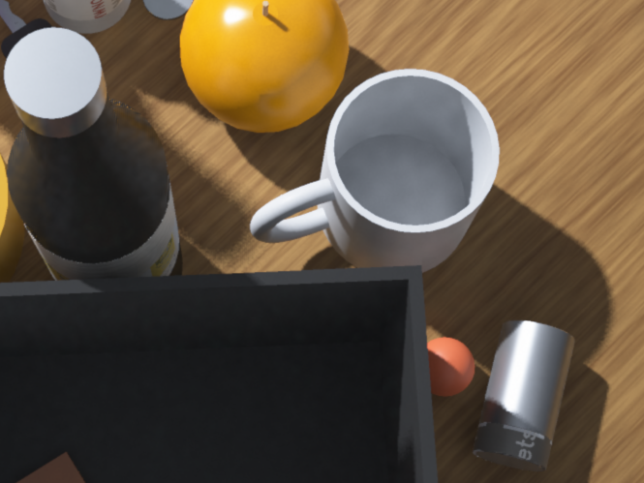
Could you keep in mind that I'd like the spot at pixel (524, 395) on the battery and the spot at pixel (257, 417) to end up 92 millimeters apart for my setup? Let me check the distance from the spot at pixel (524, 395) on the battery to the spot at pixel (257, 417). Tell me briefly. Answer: They're about 121 millimeters apart.
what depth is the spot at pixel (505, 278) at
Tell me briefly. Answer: Maybe 650 millimeters.
